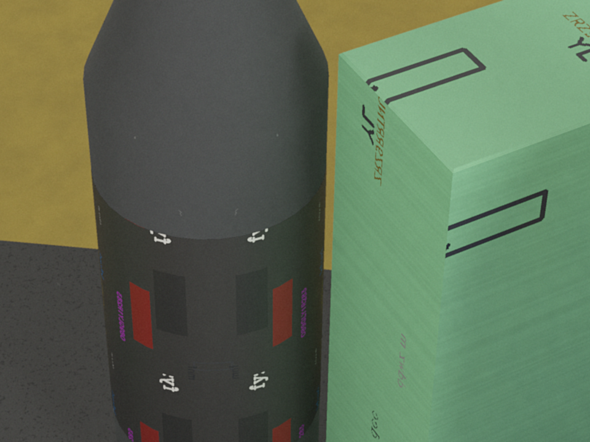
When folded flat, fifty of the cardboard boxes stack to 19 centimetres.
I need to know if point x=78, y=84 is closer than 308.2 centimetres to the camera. yes
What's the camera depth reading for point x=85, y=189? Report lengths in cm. 218 centimetres
